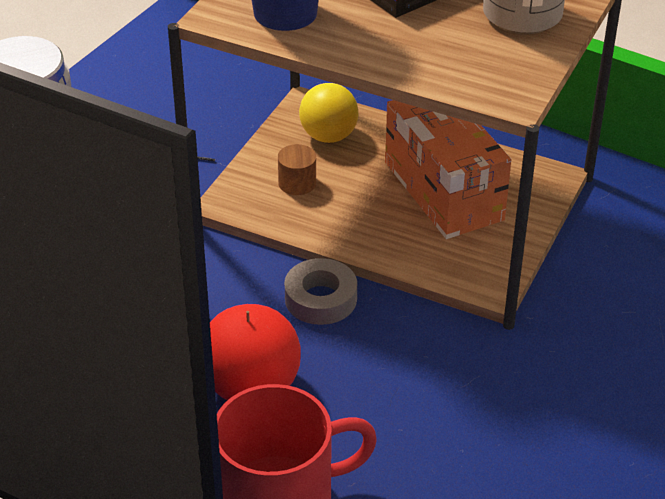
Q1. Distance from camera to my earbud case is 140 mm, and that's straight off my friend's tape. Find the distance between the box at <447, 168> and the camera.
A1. 1257 mm

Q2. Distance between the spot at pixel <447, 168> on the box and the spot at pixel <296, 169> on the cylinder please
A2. 147 mm

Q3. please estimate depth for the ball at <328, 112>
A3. 1360 mm

